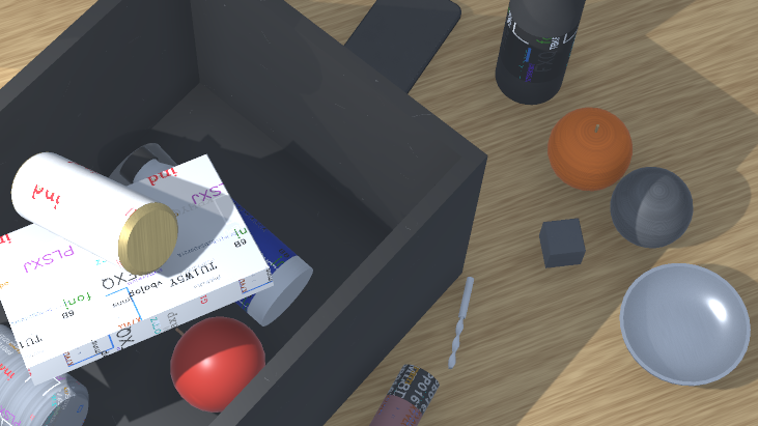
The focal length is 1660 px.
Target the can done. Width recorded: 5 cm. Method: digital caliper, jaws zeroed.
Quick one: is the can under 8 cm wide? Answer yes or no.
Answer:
yes
